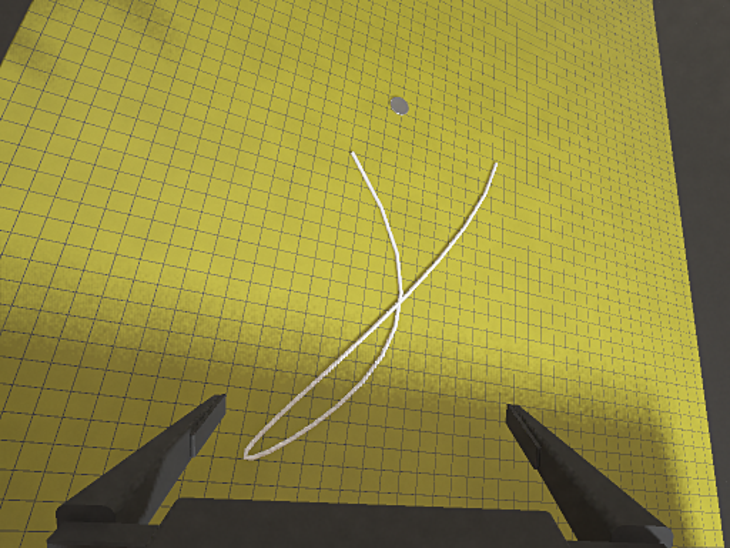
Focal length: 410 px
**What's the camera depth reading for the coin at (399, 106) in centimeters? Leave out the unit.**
50

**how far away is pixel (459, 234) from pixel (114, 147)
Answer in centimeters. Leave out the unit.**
36

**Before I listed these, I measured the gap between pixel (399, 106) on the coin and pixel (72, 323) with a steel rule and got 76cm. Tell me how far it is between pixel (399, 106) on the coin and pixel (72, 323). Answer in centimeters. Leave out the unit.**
76

